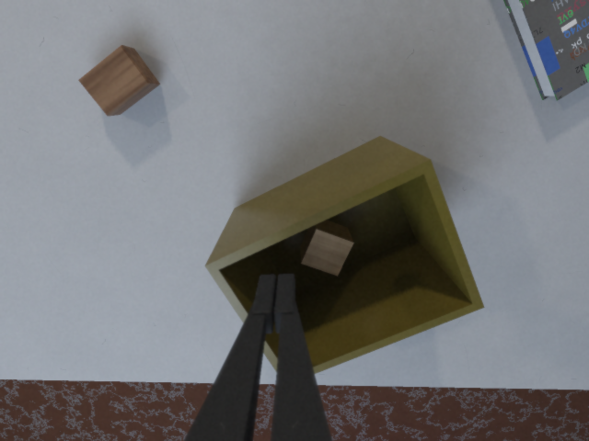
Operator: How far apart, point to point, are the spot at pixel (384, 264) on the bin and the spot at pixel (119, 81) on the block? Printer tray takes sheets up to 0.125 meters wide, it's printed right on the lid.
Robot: Around 0.199 meters.
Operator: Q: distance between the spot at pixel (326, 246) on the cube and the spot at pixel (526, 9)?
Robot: Straight line: 0.173 meters.
